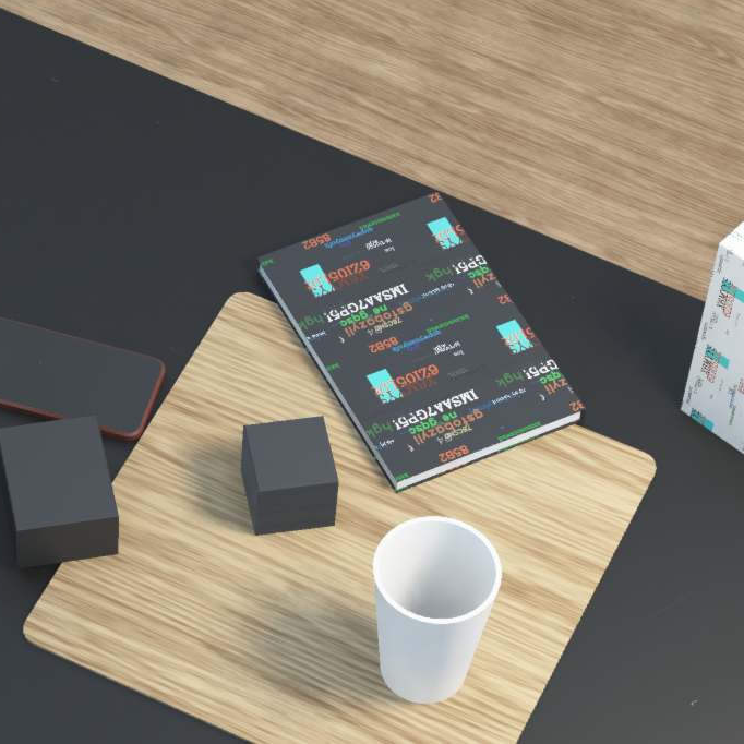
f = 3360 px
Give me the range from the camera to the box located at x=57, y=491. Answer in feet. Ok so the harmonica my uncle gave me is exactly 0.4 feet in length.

7 feet

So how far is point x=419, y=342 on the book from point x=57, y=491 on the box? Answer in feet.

0.9 feet

